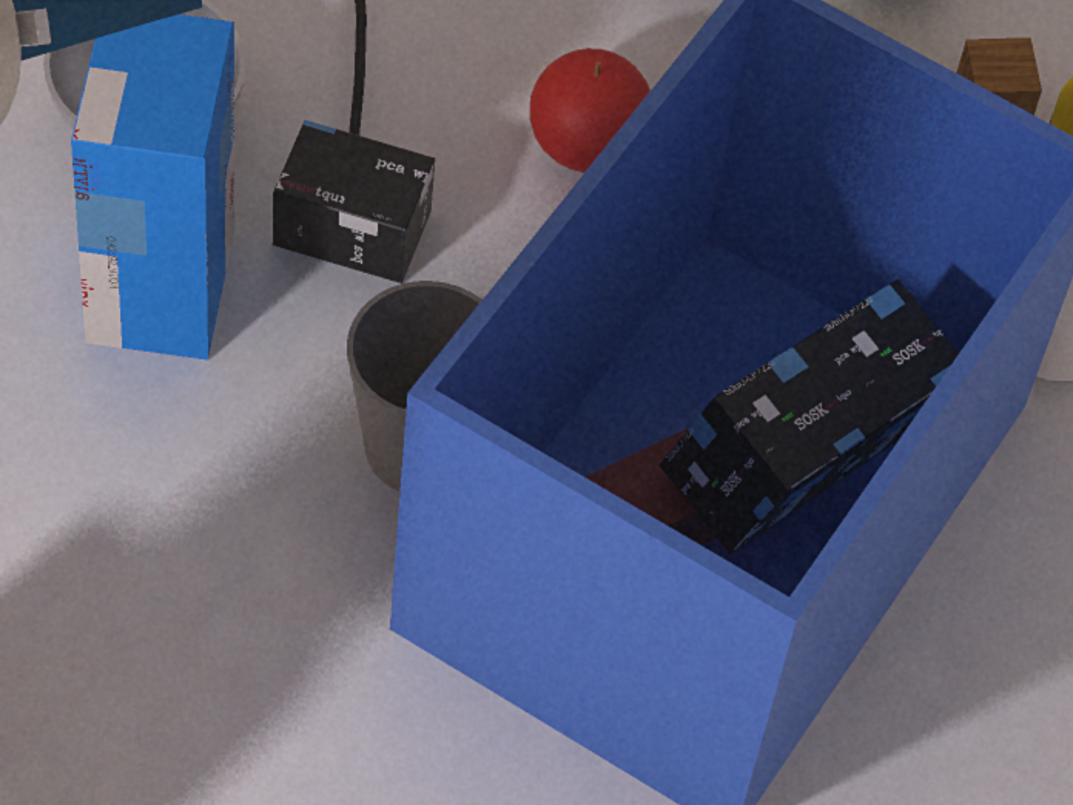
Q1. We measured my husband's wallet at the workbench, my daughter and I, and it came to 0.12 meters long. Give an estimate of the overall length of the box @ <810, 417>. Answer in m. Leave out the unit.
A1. 0.15

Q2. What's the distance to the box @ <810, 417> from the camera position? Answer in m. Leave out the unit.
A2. 1.64

